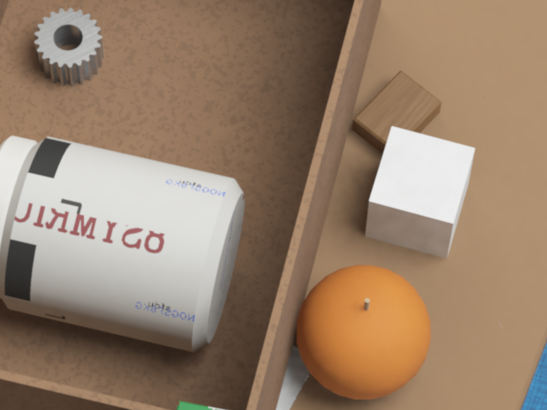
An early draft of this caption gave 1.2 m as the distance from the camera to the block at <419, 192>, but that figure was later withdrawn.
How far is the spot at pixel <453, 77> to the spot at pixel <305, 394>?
Around 0.2 m.
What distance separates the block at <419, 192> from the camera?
I'd say 1.34 m.
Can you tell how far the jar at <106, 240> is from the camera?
Roughly 1.28 m.
